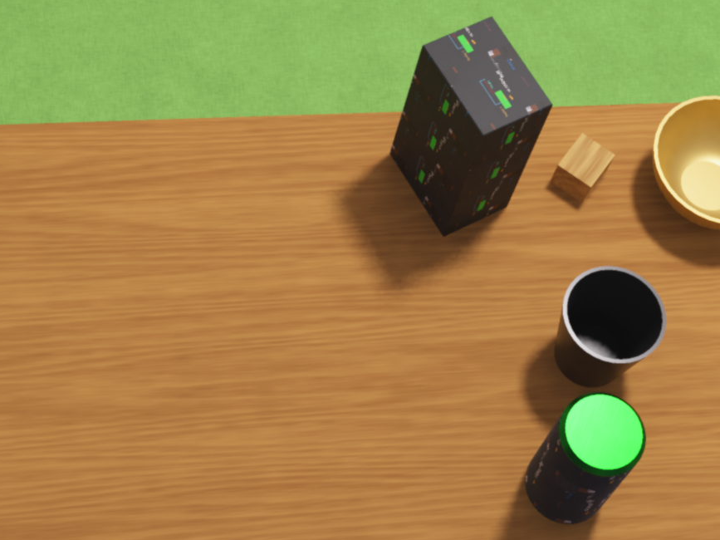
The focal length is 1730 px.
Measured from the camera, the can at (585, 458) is 4 feet away.
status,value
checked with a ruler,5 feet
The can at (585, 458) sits 5 feet from the camera.
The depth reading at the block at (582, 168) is 6 feet.
